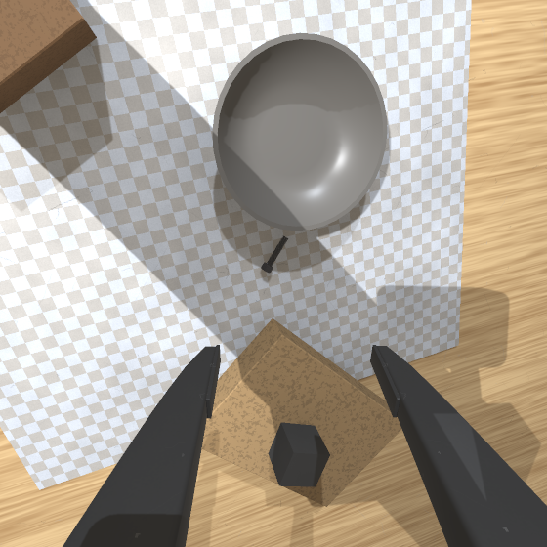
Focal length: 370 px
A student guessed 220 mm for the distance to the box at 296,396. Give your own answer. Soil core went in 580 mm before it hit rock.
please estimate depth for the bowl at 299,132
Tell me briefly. Roughly 250 mm.
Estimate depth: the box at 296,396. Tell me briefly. Roughly 297 mm from the viewpoint.
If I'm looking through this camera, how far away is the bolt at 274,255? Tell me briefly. Roughly 275 mm from the viewpoint.
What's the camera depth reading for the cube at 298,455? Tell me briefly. 276 mm, roughly.
